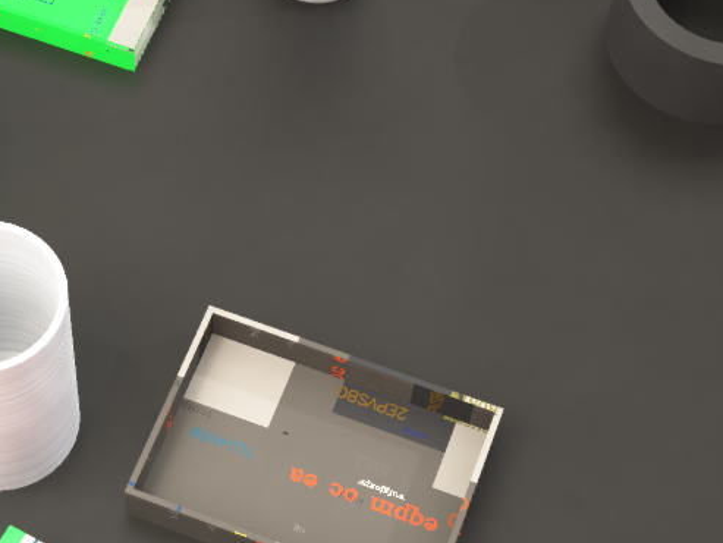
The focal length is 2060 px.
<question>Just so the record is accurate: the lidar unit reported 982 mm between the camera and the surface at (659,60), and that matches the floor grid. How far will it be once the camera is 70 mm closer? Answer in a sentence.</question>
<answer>It works out to 912 mm.</answer>
